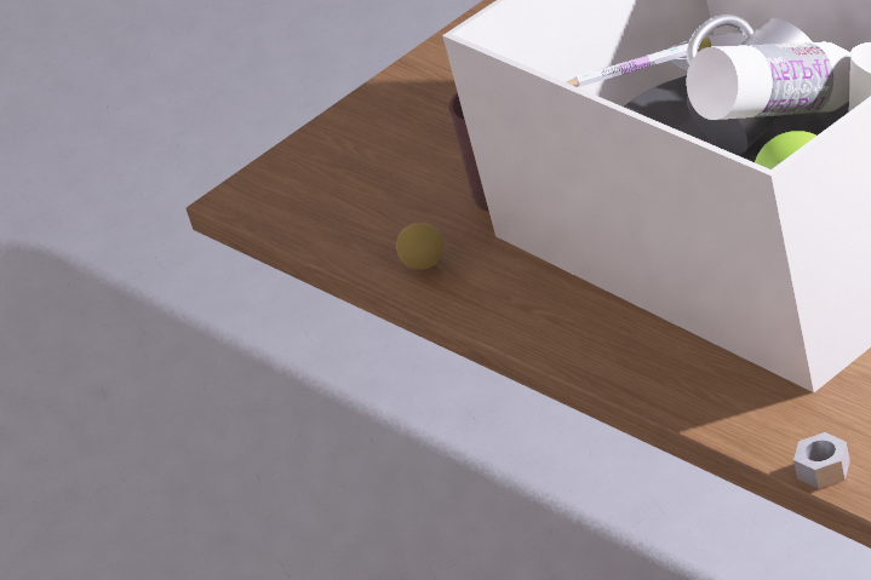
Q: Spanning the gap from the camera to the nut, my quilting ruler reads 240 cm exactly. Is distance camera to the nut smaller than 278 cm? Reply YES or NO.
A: YES.
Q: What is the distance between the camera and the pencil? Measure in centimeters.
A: 272
